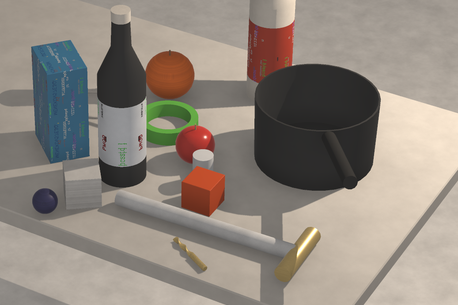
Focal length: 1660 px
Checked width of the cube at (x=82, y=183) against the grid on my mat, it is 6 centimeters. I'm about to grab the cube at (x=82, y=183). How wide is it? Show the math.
True span ~ 6.0 cm (from the question)
So the width is 6.0 cm.
